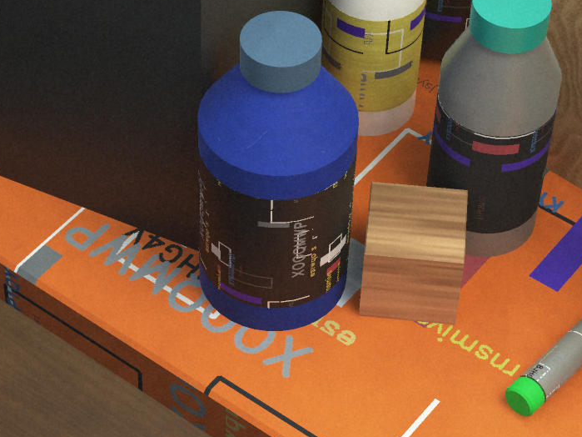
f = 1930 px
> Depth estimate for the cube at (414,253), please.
approximately 76.1 centimetres
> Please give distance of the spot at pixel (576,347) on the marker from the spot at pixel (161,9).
approximately 21.1 centimetres
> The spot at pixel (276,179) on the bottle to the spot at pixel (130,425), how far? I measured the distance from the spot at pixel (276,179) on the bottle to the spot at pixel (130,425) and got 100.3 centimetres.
100.3 centimetres
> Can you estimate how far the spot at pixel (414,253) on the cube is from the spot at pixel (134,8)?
approximately 13.4 centimetres
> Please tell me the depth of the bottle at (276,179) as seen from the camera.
approximately 65.7 centimetres
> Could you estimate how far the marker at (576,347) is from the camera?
approximately 70.2 centimetres
